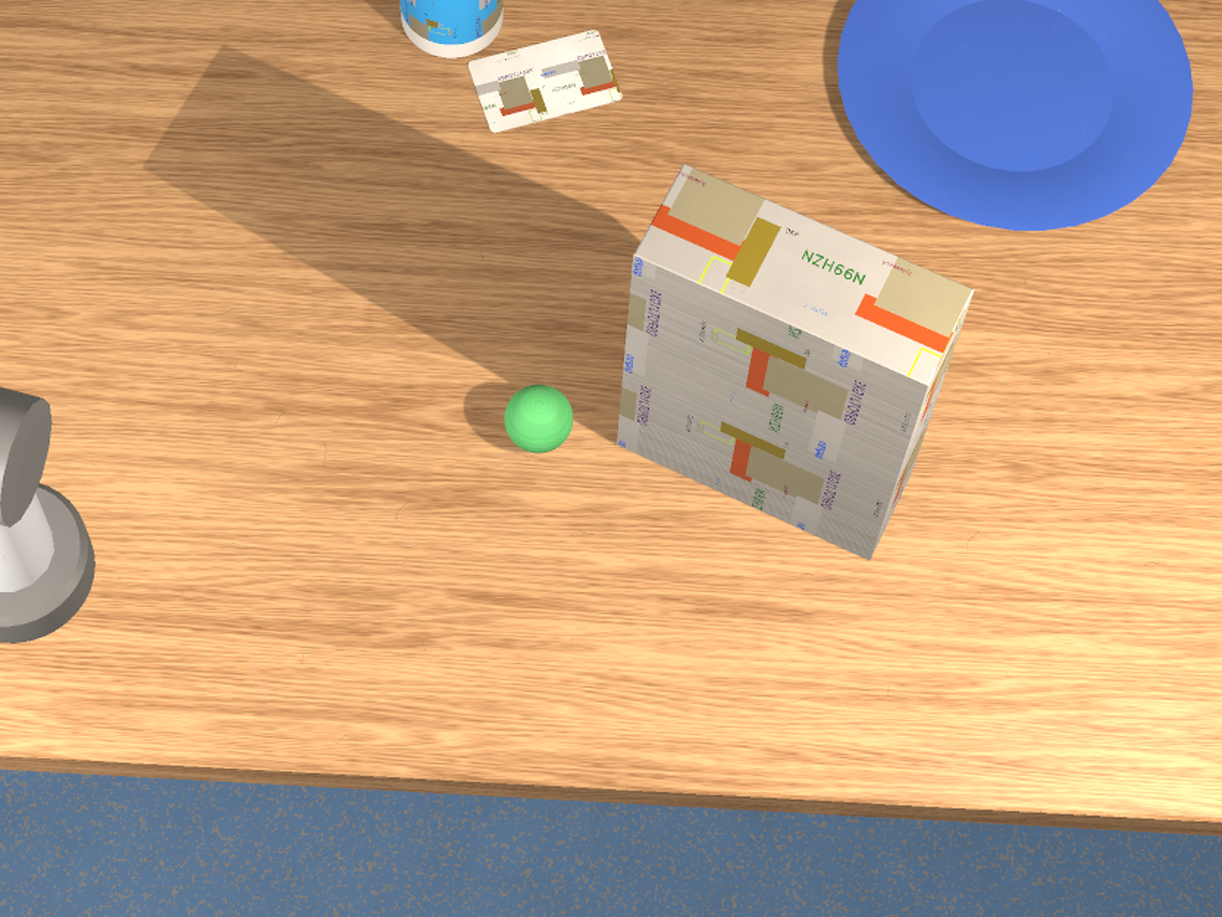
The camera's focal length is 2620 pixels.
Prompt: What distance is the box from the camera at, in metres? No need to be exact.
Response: 1.3 m

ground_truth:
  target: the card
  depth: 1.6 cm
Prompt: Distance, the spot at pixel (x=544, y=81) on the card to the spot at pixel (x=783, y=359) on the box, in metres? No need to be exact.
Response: 0.4 m

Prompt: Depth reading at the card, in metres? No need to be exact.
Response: About 1.6 m, going by the photo. Is 1.6 cm a typo?

